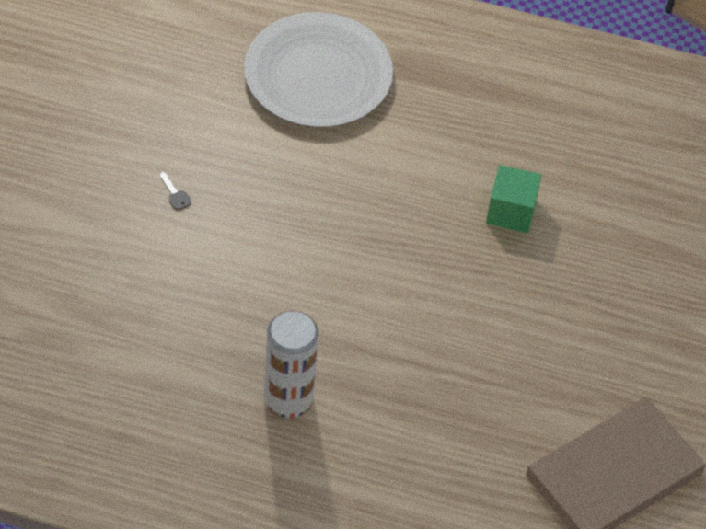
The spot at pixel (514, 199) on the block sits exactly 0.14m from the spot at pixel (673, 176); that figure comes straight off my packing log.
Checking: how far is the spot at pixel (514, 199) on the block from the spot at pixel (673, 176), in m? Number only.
0.14
